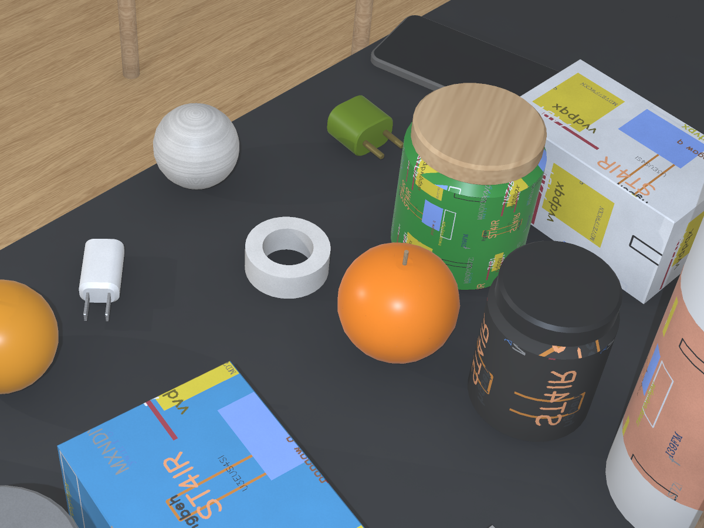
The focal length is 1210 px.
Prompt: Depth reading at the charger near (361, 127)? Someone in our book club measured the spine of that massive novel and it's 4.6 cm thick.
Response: About 83.1 cm

